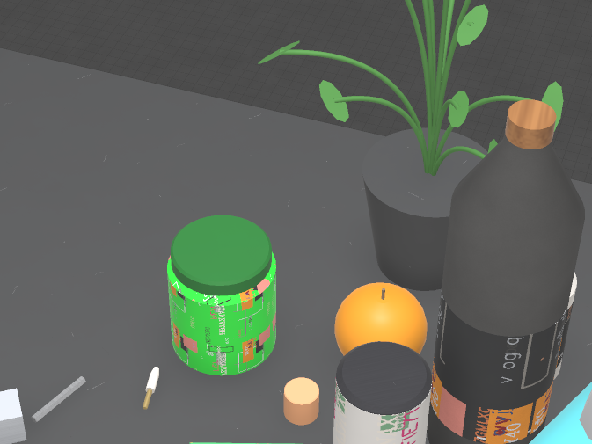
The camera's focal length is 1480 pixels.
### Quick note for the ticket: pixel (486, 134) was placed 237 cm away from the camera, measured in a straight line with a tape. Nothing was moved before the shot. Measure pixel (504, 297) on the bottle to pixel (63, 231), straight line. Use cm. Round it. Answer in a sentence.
The straight-line distance between pixel (504, 297) on the bottle and pixel (63, 231) is 47 cm.

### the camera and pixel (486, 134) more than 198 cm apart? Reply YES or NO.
YES

